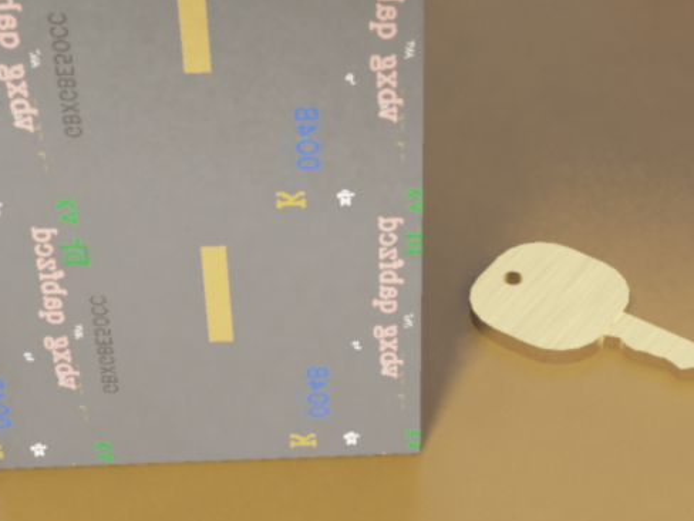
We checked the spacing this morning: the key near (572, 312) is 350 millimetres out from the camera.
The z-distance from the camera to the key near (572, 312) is 350 millimetres.
